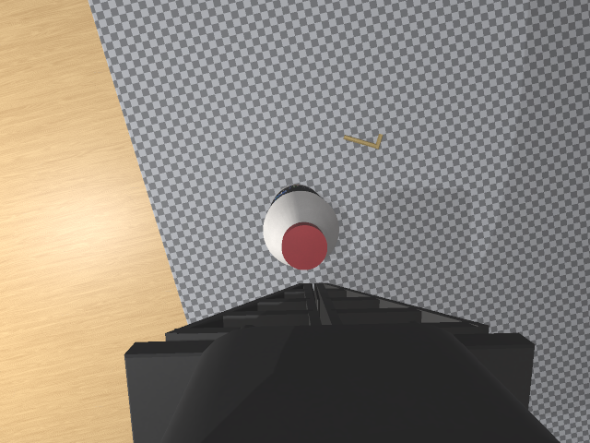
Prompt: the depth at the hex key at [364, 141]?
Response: 39.5 cm.

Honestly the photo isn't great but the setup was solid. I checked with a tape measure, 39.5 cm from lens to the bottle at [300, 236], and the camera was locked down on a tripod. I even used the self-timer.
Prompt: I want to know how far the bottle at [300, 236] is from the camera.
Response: 39.5 cm.

